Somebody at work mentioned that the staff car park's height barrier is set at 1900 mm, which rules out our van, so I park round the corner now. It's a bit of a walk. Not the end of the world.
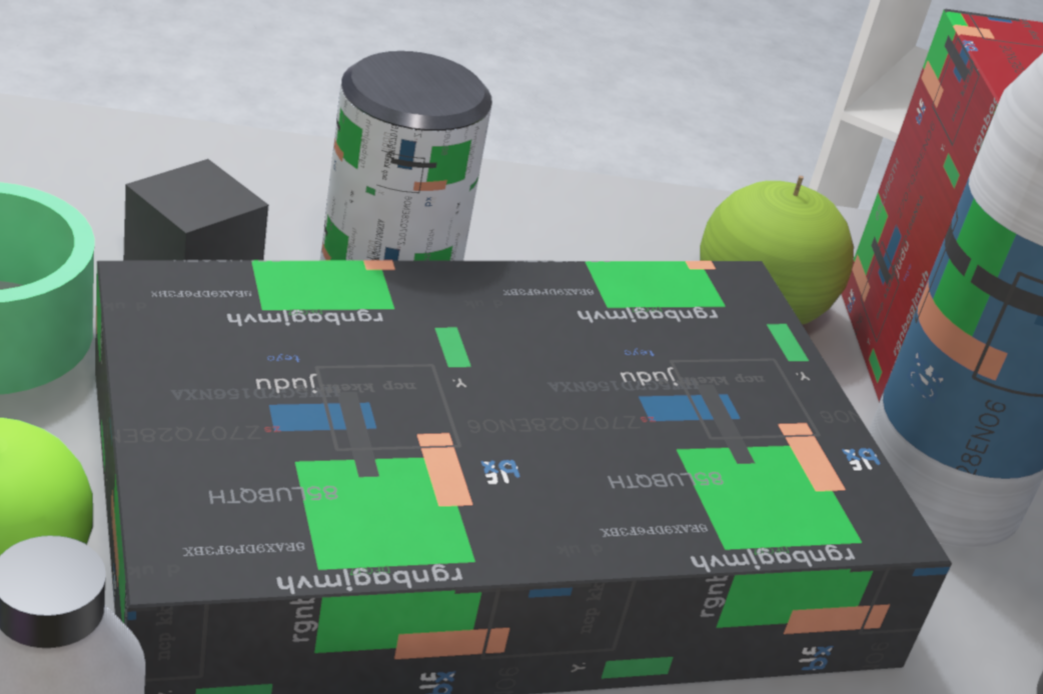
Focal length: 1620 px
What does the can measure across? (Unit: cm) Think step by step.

Distance from the camera ≈ 70.5 cm
Edges: (332, 151), (479, 169)
Apparent size = √((479 - 332)² + (169 - 151)²) = 148 px
Actual size = distance from the camera × apparent size / focal length = 70.5 × 148 / 1620 = 6.4 cm
